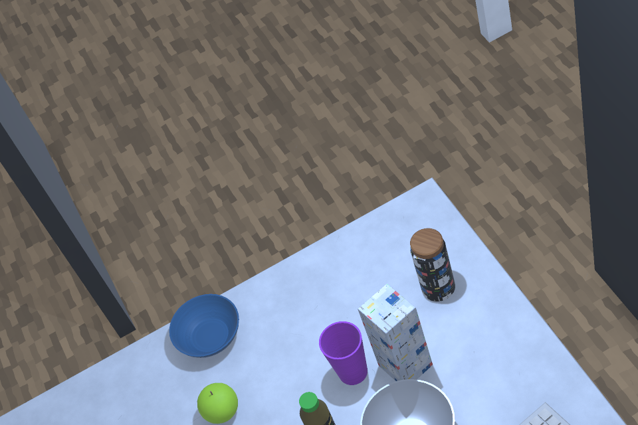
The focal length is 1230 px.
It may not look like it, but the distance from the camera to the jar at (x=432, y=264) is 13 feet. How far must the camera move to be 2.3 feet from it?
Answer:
10.7 feet
